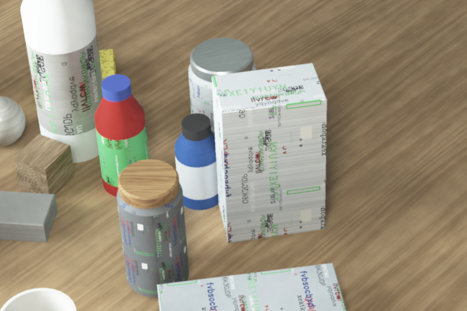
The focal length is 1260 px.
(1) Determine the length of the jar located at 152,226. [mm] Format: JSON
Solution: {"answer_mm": 125}
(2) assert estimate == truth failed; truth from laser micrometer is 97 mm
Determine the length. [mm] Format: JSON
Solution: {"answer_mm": 97}
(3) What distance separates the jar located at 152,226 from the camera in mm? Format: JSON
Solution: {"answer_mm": 915}
